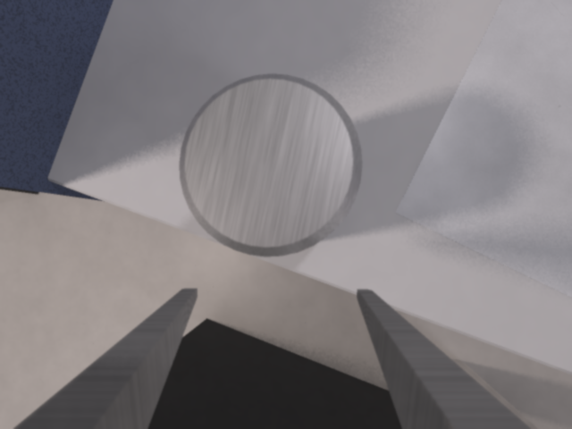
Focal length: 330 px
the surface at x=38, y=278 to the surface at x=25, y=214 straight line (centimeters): 21.5
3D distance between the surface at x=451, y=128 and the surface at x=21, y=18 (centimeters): 28
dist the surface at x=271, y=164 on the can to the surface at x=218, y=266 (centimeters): 93.6
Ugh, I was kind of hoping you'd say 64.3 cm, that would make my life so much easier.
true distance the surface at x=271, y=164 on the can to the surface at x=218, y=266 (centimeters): 93.6
